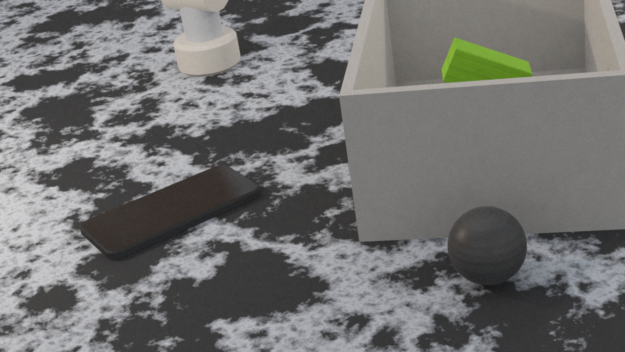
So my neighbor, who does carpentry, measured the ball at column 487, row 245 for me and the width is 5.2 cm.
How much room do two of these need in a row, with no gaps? 10.4 cm
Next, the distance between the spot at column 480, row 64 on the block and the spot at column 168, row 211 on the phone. 27.9 cm
